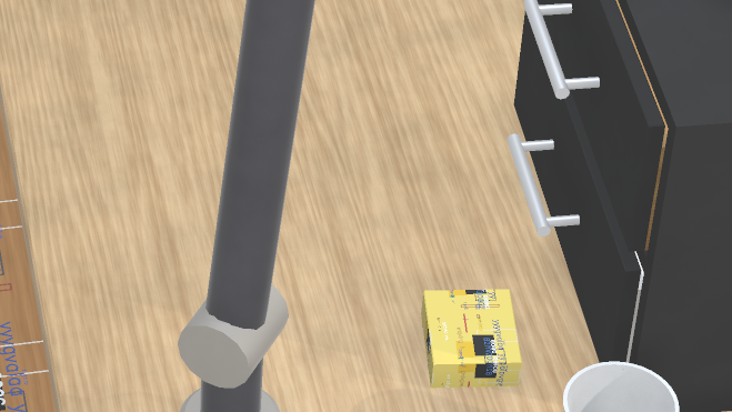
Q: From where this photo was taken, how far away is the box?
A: about 206 centimeters
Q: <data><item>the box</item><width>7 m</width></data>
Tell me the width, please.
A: Roughly 7 centimeters. The 7 m figure must have the wrong number or unit.
